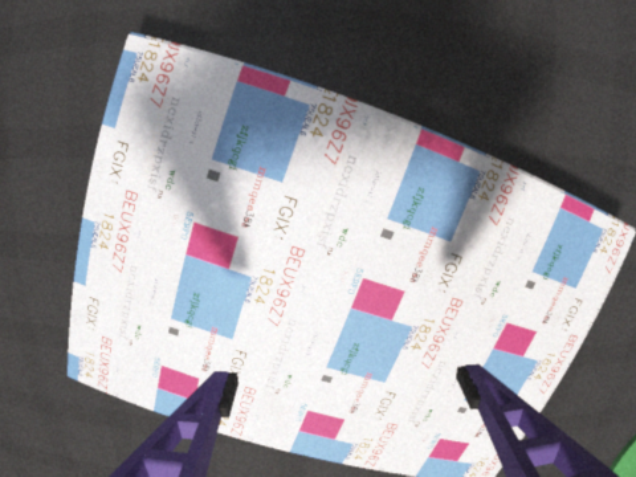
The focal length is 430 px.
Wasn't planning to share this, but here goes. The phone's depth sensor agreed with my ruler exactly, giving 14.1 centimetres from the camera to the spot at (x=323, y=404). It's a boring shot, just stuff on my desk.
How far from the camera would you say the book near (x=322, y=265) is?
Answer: 12.7 centimetres from the camera.
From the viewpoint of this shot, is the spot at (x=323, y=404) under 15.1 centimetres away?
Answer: yep
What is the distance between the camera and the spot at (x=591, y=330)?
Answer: 15.1 centimetres.
